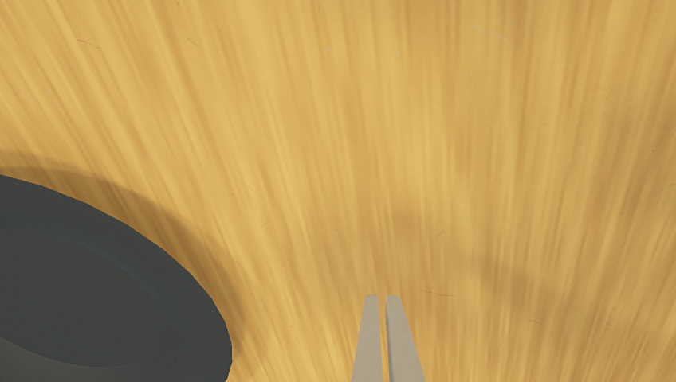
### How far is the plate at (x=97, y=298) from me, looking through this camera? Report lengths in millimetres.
That's 192 millimeters.

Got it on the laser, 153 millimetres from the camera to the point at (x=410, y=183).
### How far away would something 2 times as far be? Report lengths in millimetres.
That comes to 306 millimeters.

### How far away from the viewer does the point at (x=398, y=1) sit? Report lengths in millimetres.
118 millimeters from the camera.

